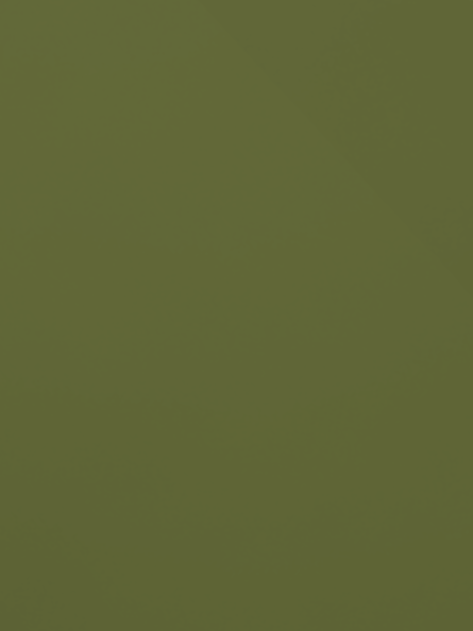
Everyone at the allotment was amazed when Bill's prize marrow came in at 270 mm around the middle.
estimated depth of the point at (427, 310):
153 mm
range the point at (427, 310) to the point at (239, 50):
45 mm
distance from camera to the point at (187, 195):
150 mm
